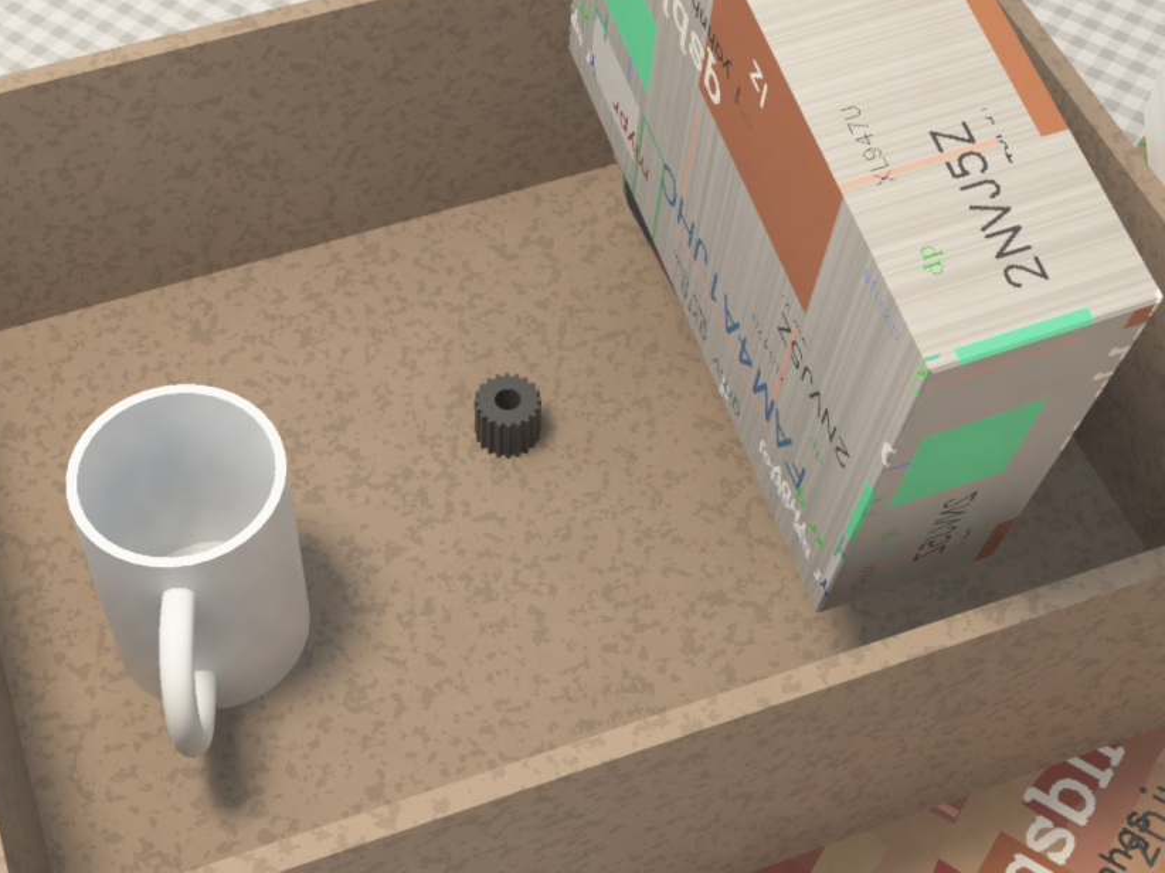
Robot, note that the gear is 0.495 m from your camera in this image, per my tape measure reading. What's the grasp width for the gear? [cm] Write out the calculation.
Depth = 49.5 cm (from the question)
Edge pixels: (475, 415), (540, 415)
Size in the image = 540 - 475 = 65 px
Focal length ≈ 1910 px
Real size = depth × size in the image / focal length = 49.5 × 65 / 1910 = 1.7 cm
